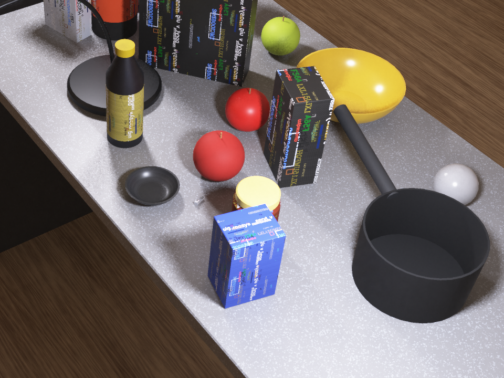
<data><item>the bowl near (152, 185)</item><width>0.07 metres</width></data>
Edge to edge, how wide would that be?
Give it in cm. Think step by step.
Actual size: about 7.0 cm, as given
Answer: 7.0 cm
